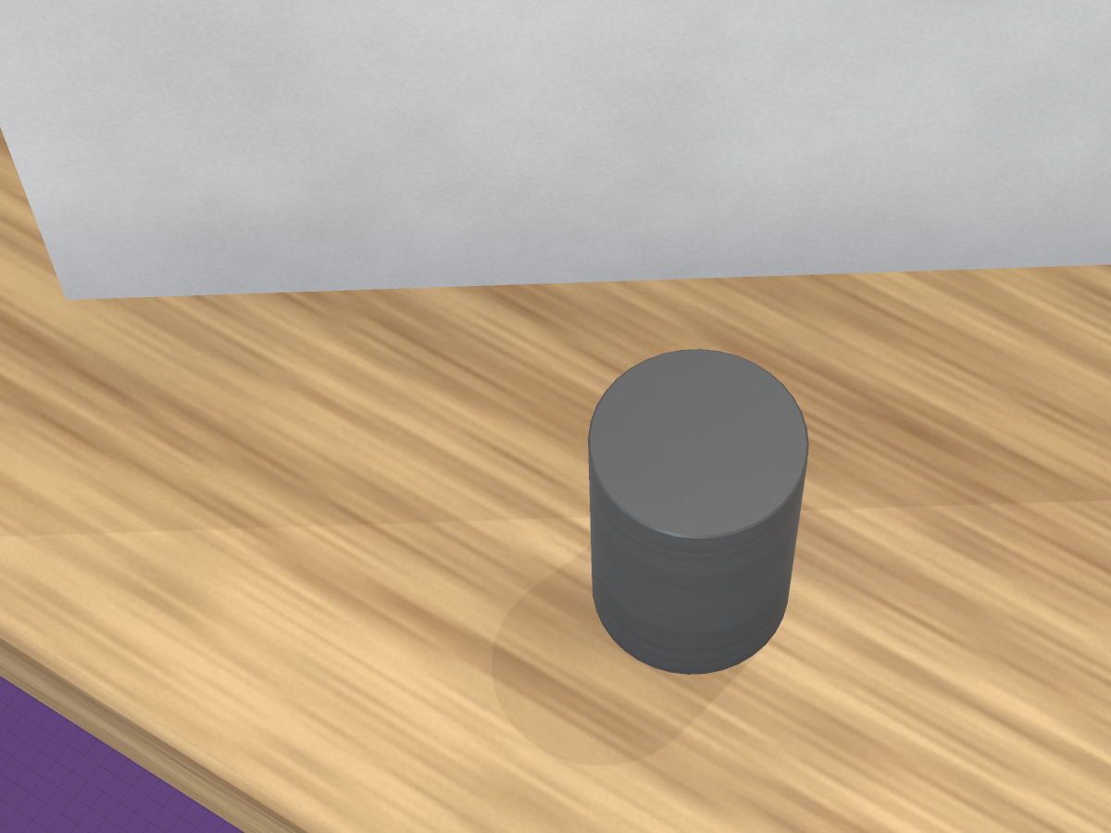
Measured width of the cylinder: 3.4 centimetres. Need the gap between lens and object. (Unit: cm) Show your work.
Physical span = 3.4 cm, as given
Opposite edges: (590, 511), (800, 511)
Span in the image = 800 - 590 = 210 px
Focal length ≈ 2220 px
Distance from the camera = focal length × physical span / span in the image = 2220 × 3.4 / 210 = 35.9 cm
